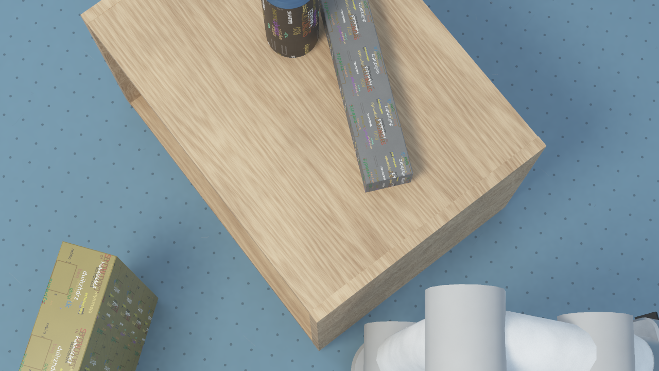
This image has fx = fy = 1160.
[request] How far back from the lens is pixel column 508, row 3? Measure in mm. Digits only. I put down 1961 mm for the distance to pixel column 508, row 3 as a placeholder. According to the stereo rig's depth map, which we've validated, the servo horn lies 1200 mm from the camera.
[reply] 1456
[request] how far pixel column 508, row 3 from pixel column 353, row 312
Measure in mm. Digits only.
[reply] 469
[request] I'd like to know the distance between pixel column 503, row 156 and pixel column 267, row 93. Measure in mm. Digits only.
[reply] 240
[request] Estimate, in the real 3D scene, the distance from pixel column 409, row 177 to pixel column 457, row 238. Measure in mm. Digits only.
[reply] 252
